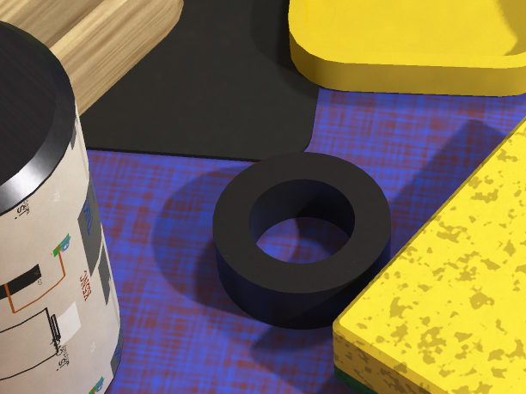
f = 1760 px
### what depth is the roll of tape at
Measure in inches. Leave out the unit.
21

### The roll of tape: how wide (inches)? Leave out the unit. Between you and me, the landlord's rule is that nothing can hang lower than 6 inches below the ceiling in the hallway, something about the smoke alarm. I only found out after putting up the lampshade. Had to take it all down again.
2

